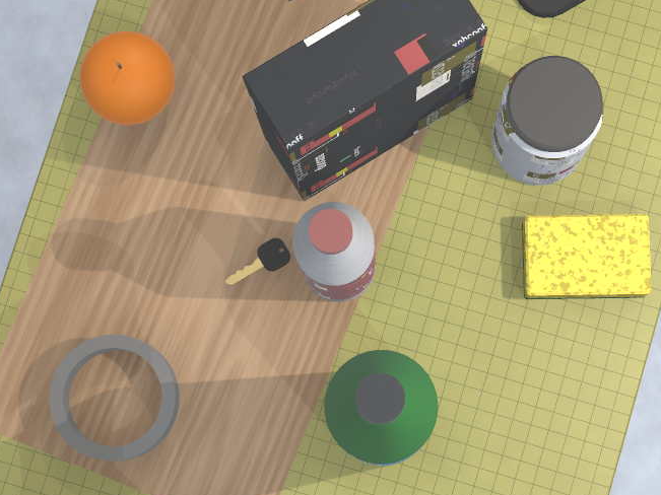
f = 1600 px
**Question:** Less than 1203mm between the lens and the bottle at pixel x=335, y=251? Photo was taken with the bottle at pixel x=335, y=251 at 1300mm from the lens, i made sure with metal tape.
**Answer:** no

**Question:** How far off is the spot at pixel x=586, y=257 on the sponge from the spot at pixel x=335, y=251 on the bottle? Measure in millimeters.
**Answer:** 291mm

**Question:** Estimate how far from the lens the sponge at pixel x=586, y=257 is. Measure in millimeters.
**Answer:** 1474mm

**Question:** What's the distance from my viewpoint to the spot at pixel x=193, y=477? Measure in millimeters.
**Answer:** 1494mm

